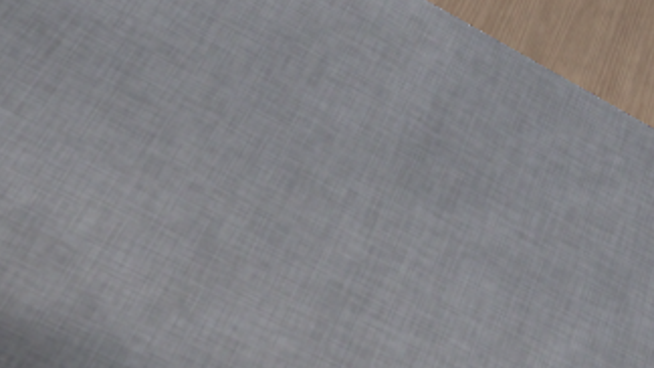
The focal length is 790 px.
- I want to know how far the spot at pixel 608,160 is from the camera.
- About 0.364 m.
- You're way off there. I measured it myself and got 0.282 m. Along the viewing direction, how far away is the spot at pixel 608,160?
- From what you told me, 0.282 m.
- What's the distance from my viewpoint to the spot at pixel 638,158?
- Depth: 0.285 m.
